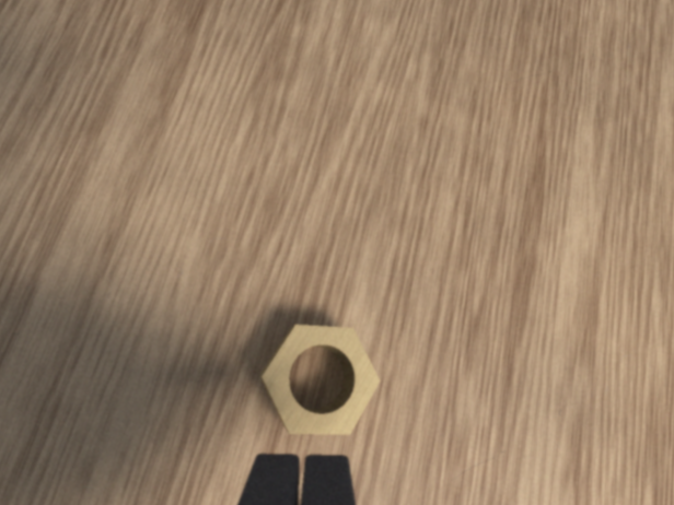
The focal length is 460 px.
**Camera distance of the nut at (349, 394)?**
about 14.6cm

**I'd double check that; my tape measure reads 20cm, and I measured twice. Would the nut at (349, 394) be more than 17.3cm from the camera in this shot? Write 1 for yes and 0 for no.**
1

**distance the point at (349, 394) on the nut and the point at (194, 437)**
about 7cm

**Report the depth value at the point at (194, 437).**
about 20.2cm

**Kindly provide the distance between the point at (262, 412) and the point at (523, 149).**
about 20.8cm

